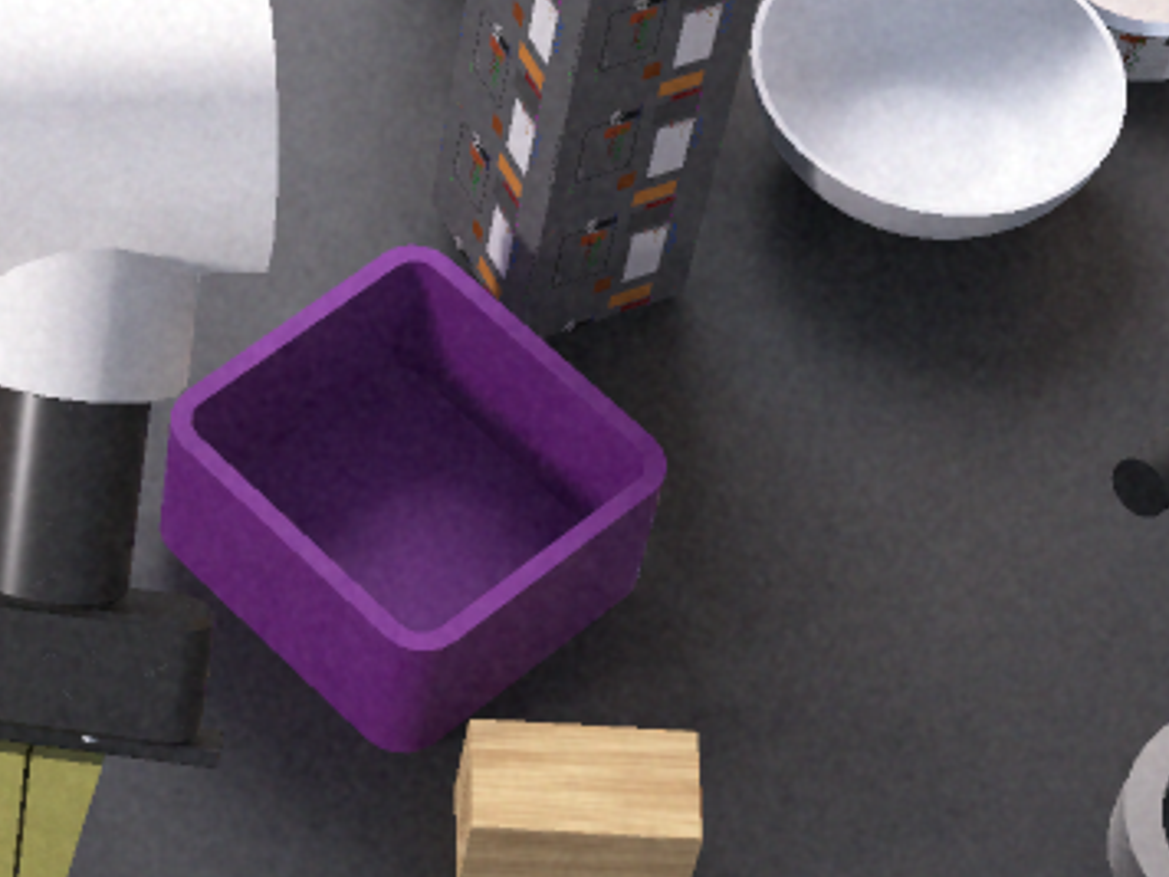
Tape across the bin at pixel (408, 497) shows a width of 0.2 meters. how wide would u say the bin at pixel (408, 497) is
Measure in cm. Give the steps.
Real size ≈ 20.0 cm (as stated)
So the width is 20.0 cm.
